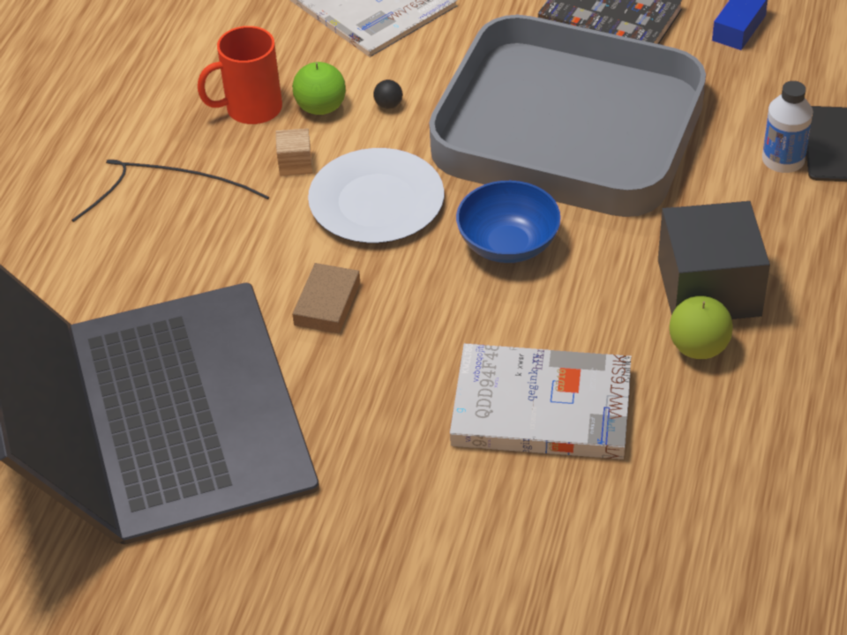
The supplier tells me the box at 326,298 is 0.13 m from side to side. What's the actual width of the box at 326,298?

0.13 m

